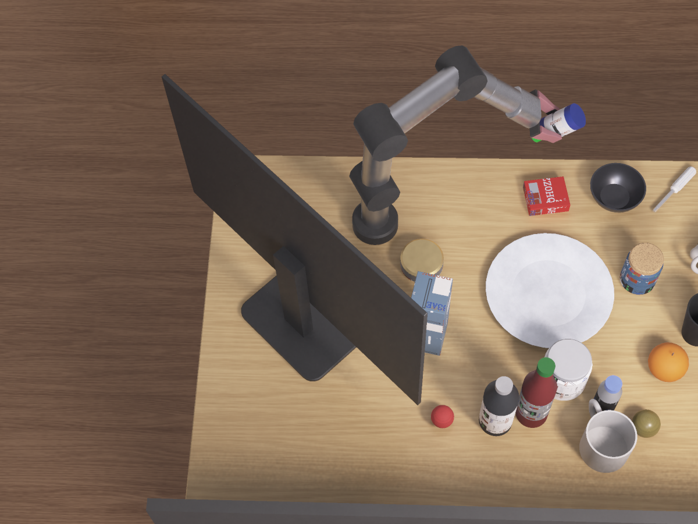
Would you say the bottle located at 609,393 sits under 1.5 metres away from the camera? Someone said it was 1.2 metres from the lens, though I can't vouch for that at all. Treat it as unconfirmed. no
